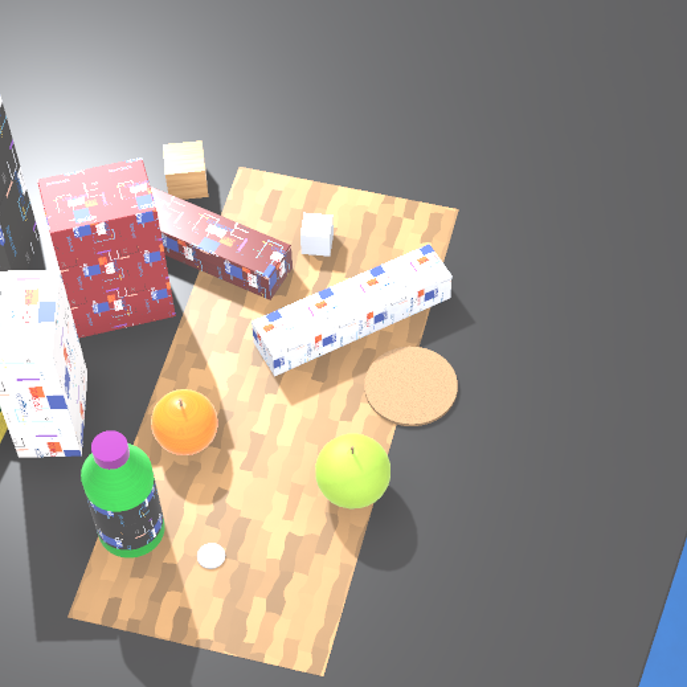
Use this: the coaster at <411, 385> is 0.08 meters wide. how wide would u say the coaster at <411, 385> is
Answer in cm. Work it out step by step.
Physical size ≈ 8.0 cm (your figure)
Answer: 8.0 cm
